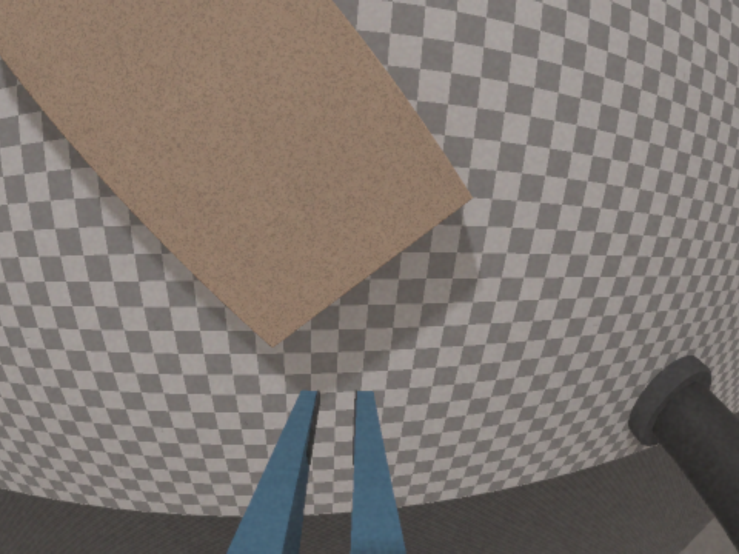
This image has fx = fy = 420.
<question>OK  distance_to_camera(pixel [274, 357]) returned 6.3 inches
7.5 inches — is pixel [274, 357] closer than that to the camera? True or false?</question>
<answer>True</answer>
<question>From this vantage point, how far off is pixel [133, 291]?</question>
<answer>5.4 inches</answer>
